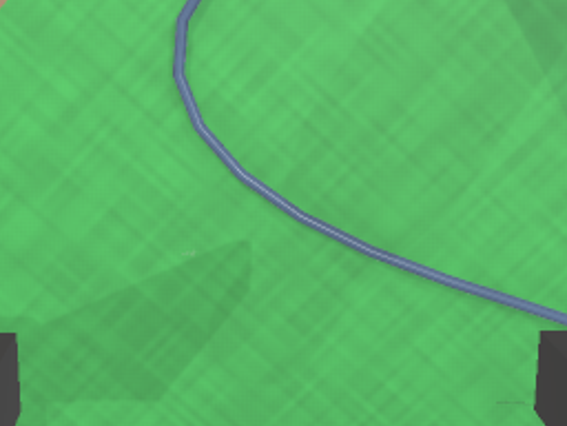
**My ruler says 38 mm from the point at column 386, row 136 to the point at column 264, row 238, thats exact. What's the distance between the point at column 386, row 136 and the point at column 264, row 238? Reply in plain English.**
Straight-line distance, the point at column 386, row 136 to the point at column 264, row 238: 38 mm.

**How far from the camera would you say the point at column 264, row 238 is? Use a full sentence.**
The camera sees the point at column 264, row 238 at a depth of 203 mm.

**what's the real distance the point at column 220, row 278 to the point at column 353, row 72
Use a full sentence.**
Between the point at column 220, row 278 and the point at column 353, row 72, the distance is 59 mm.

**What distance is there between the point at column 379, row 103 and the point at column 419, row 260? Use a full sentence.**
The 3D distance between the point at column 379, row 103 and the point at column 419, row 260 comes to 40 mm.

